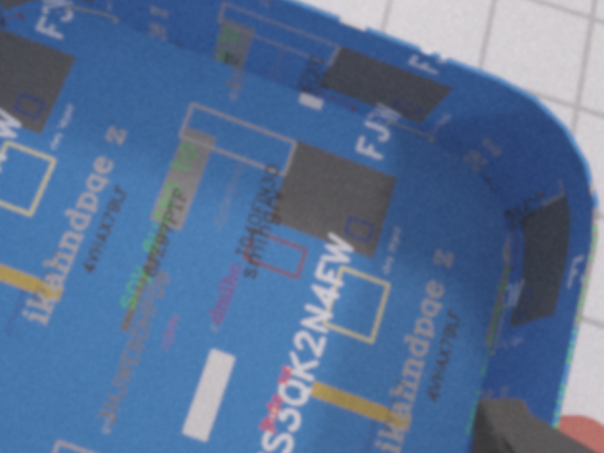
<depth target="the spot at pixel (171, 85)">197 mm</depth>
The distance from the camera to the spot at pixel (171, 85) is 197 mm.
